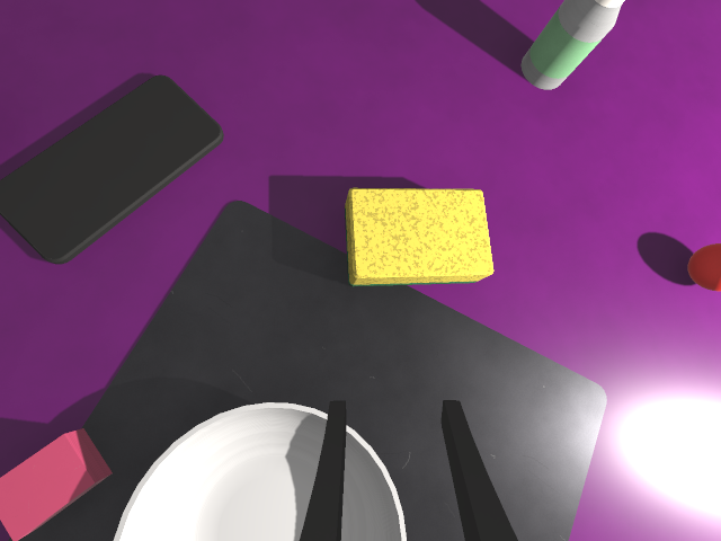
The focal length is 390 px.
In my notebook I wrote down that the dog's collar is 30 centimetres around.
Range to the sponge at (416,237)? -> 27.8 centimetres
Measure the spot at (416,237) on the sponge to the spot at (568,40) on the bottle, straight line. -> 21.2 centimetres
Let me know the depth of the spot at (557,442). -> 29.1 centimetres
